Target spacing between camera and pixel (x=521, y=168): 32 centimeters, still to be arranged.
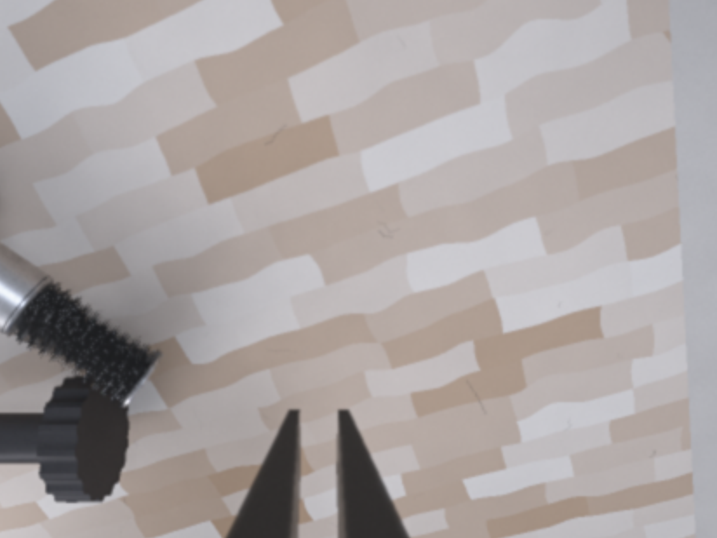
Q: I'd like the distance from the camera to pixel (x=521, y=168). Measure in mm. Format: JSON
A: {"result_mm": 145}
